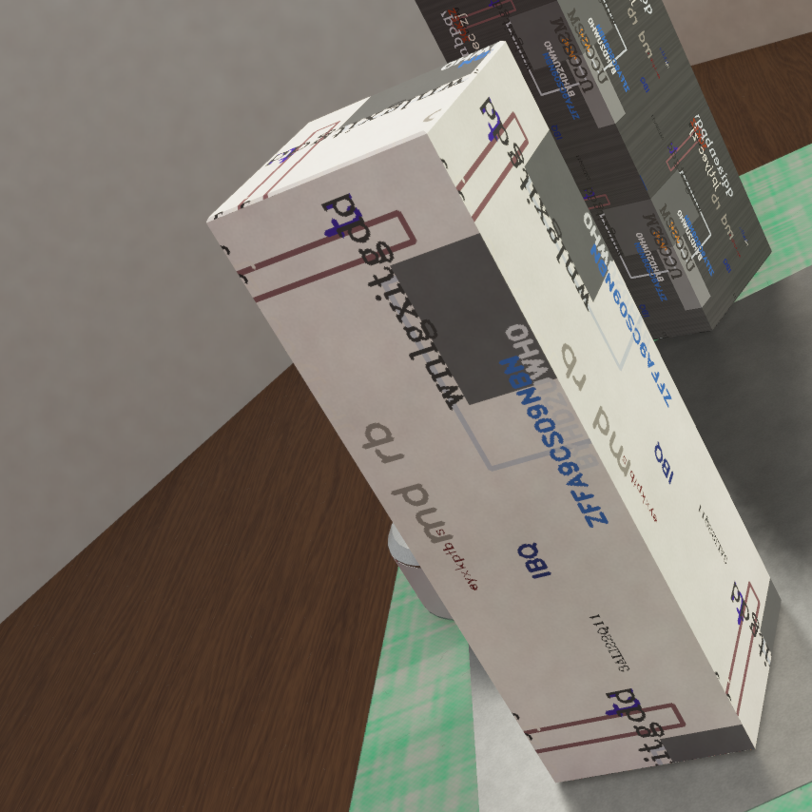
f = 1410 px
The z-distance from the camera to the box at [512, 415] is 35.9 centimetres.
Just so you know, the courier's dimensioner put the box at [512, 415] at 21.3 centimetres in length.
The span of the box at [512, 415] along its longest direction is 21.3 centimetres.
